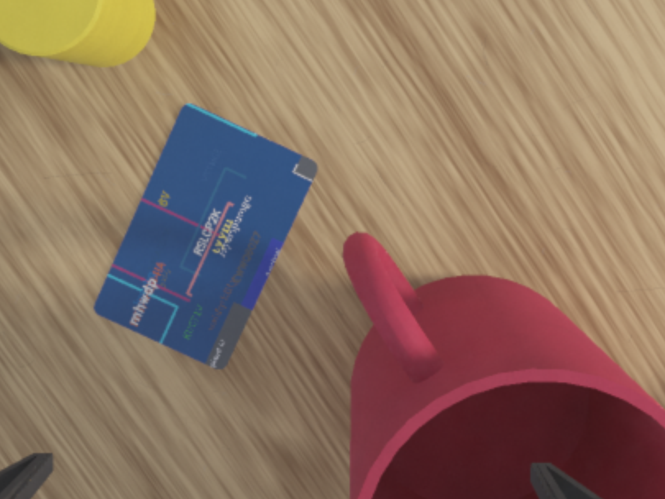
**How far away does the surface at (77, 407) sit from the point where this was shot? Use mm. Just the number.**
311

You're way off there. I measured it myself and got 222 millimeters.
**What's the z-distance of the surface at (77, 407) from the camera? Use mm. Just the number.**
222

